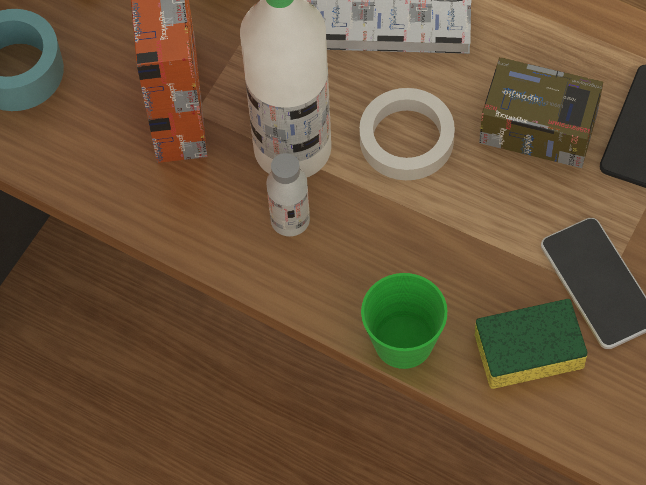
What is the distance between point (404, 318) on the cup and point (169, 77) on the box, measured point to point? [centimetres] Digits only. 36
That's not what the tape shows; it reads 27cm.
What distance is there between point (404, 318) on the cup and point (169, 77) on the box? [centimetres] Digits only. 27
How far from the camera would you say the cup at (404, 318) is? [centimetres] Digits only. 156
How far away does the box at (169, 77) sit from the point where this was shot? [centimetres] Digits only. 152
